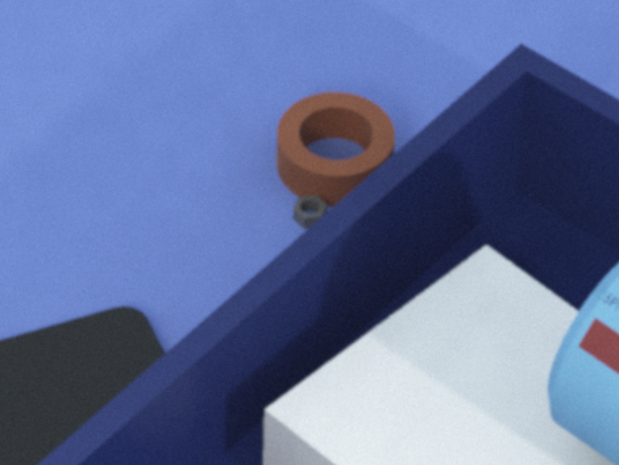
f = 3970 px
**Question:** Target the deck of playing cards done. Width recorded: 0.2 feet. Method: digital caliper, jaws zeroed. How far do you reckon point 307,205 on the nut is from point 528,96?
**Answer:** roughly 0.4 feet

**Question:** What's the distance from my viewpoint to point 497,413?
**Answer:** roughly 5.1 feet

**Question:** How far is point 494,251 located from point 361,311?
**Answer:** roughly 0.2 feet

